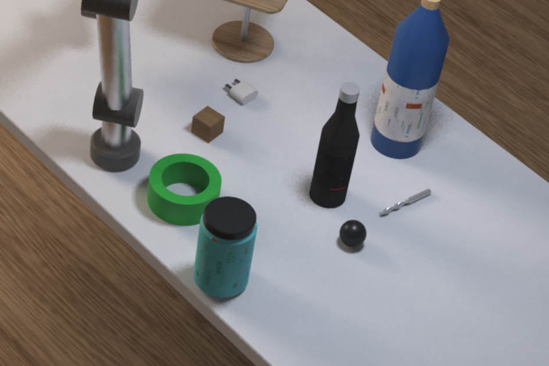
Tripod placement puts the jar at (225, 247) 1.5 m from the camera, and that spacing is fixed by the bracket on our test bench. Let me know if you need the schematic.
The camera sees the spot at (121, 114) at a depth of 1.6 m.
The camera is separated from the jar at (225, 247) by 1.5 m.
